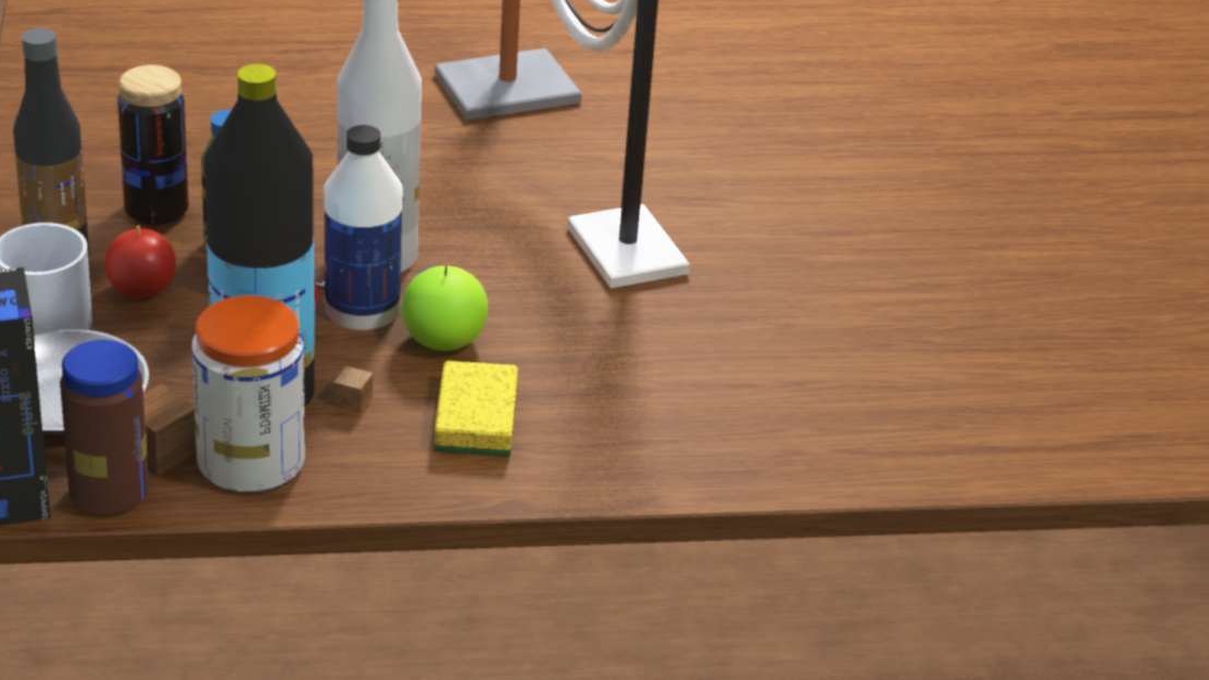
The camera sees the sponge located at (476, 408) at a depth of 6.3 ft.
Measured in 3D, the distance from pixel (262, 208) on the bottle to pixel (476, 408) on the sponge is 0.8 ft.
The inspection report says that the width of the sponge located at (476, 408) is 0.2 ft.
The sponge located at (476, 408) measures 0.2 ft across.
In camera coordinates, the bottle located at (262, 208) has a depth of 5.6 ft.
